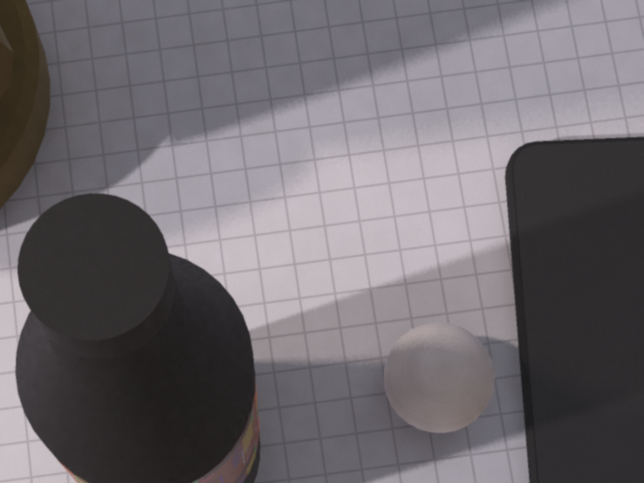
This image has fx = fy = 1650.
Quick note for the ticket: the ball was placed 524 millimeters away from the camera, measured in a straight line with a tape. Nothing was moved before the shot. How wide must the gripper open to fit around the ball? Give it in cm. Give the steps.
Distance from the camera = 52.4 cm (your figure)
Edges: (384, 377), (494, 377)
Apparent size = 494 - 384 = 110 px
Real size = distance from the camera * apparent size / focal length = 52.4 * 110 / 1650 = 3.5 cm
